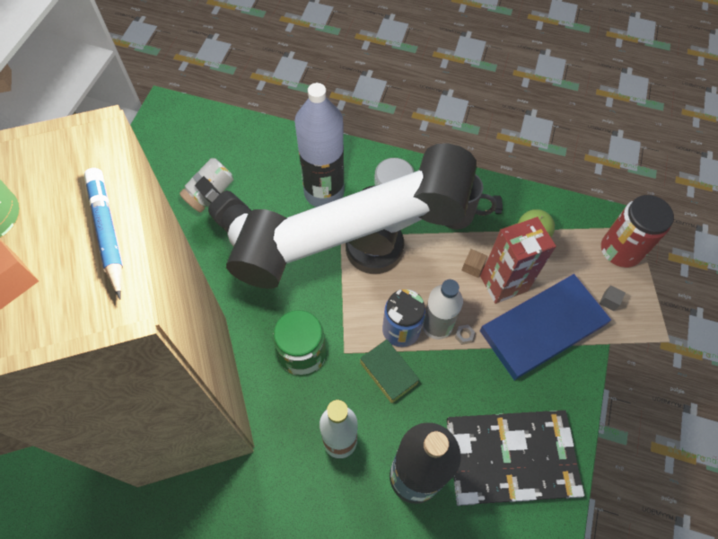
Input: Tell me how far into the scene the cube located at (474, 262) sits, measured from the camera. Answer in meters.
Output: 1.212
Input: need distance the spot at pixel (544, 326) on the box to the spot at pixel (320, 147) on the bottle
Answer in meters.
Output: 0.537
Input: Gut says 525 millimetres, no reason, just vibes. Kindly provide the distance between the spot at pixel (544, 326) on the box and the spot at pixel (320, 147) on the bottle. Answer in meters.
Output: 0.537
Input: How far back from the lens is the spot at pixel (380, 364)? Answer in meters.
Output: 1.125
